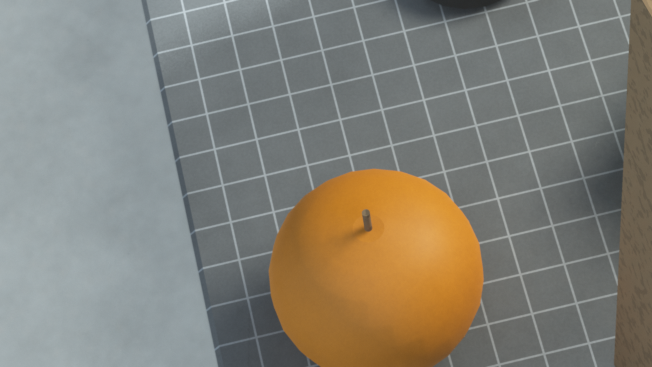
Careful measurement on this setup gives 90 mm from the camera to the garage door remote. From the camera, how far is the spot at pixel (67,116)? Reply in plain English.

About 1688 mm.

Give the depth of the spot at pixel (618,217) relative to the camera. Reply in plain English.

Its depth is about 741 mm.

